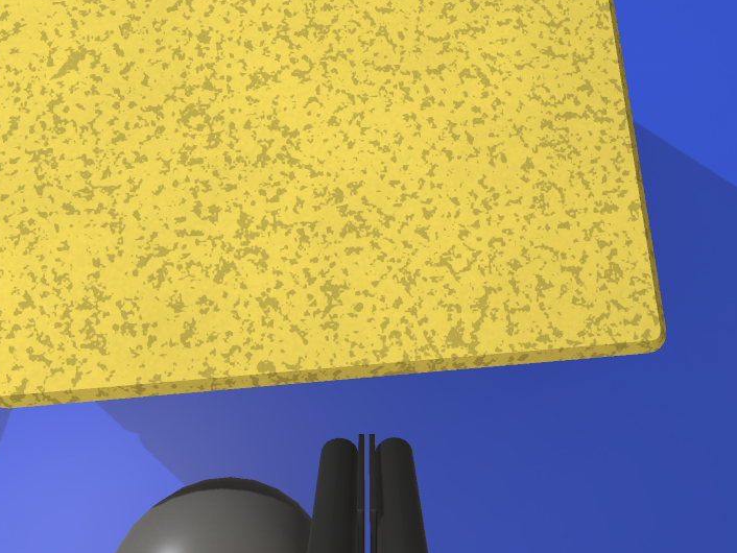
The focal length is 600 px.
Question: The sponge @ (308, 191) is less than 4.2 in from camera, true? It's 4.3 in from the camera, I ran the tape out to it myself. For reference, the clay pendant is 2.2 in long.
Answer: no

